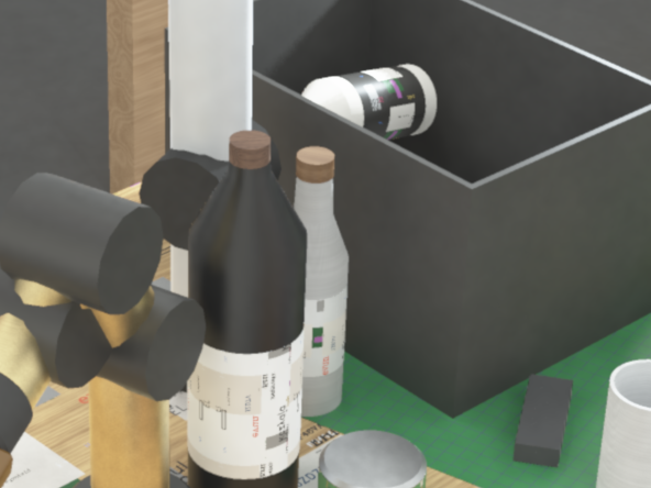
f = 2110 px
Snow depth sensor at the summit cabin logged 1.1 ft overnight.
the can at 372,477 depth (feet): 5.4
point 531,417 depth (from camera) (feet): 5.7
